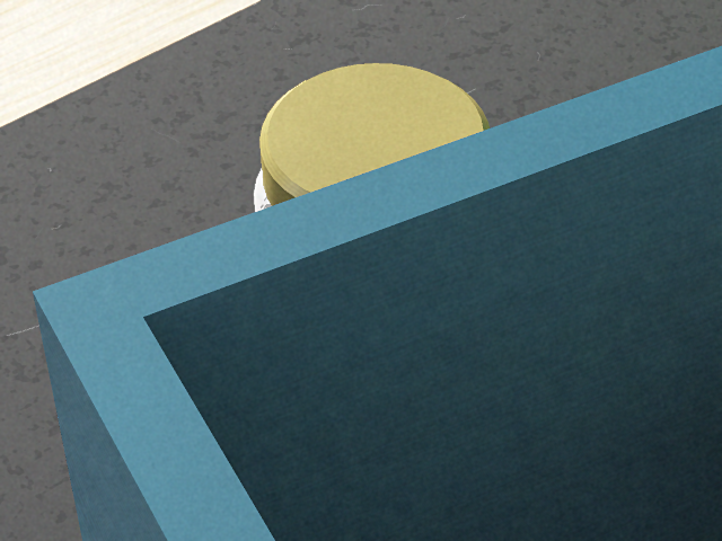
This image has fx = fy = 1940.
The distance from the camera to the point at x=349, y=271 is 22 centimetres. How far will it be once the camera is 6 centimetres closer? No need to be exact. 16 centimetres.
